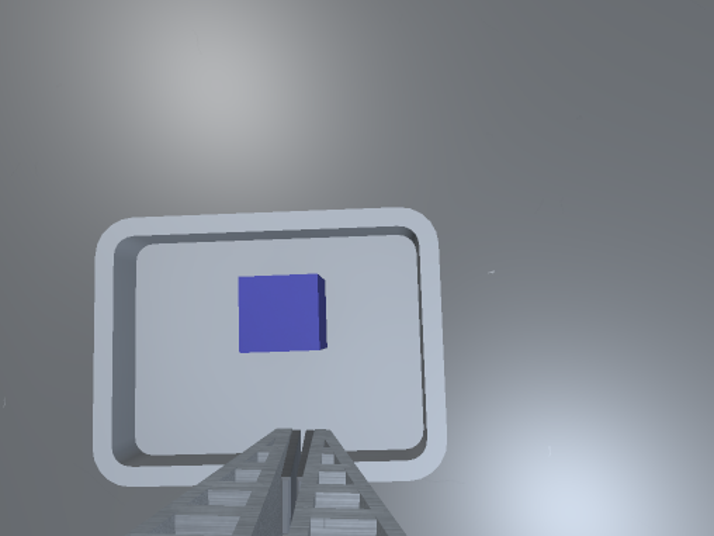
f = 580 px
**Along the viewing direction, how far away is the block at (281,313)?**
23 centimetres.

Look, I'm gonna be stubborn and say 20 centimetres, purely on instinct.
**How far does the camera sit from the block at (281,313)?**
23 centimetres.

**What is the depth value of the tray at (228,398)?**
26 centimetres.

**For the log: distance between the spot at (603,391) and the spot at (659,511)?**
5 centimetres.

